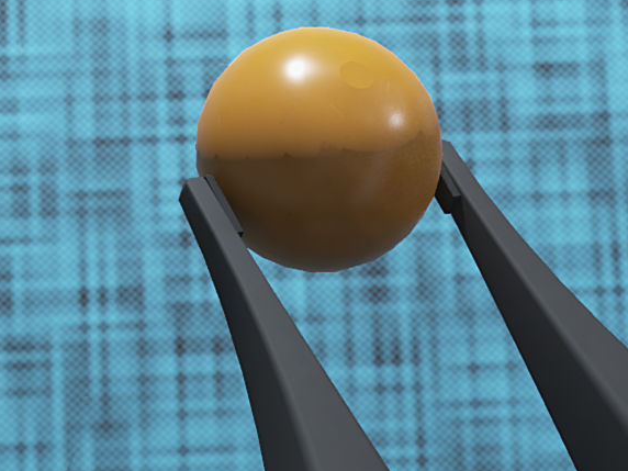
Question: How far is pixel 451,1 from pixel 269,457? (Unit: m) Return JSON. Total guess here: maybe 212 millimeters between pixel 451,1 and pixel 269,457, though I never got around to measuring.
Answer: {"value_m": 0.281}

